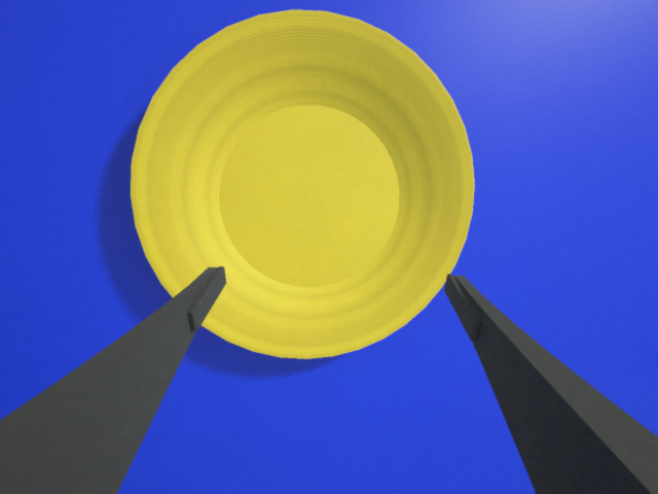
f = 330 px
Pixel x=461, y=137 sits 21 centimetres from the camera.
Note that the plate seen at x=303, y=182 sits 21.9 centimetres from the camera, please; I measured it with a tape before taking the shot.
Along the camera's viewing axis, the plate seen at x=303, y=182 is 21.9 centimetres out.
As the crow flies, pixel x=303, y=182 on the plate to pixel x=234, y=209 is 4.9 centimetres.
